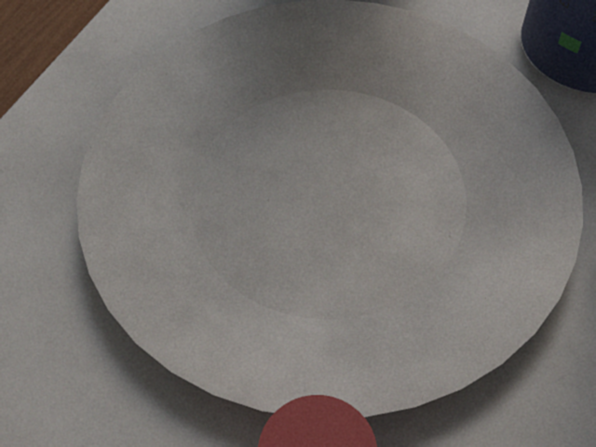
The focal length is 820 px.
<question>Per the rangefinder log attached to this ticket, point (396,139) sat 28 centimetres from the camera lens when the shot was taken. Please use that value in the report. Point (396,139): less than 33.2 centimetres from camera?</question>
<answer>Yes.</answer>
